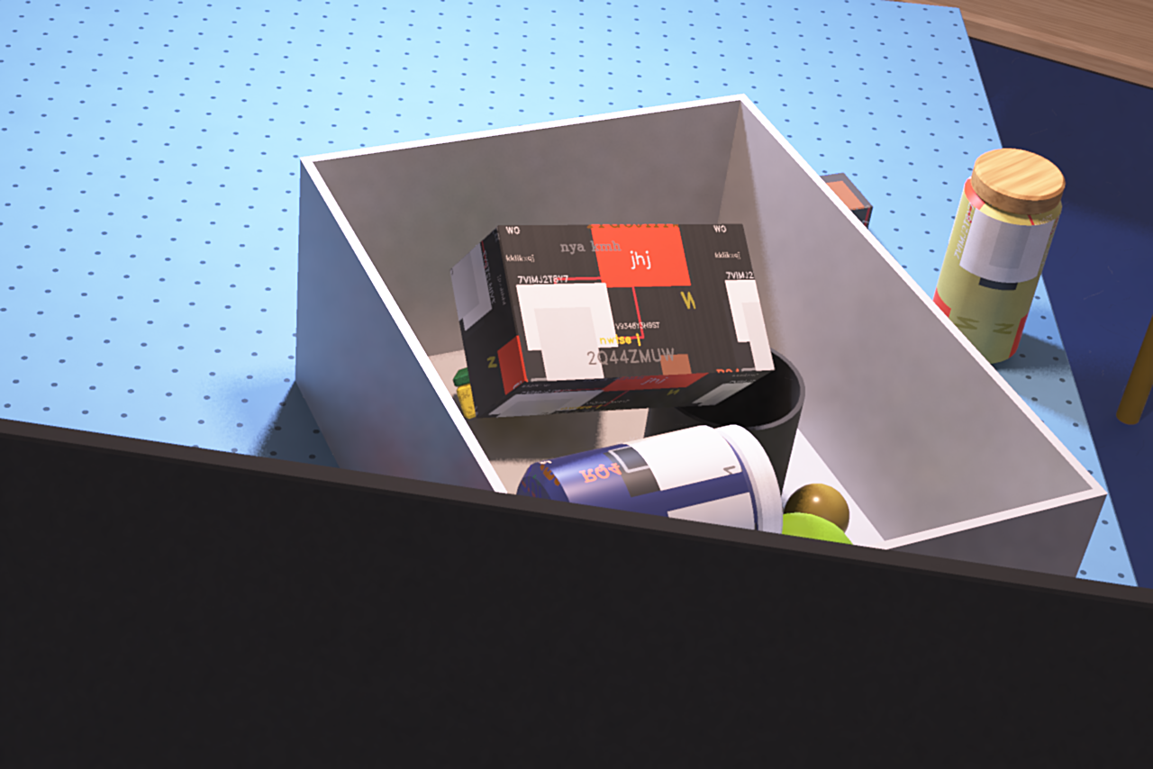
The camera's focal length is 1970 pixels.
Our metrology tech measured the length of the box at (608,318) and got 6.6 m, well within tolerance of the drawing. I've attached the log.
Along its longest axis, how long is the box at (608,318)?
I think there's been a mix-up: it looks like 6.6 inches, not 6.6 m.
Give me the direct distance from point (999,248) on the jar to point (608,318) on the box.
Roughly 14.3 inches.
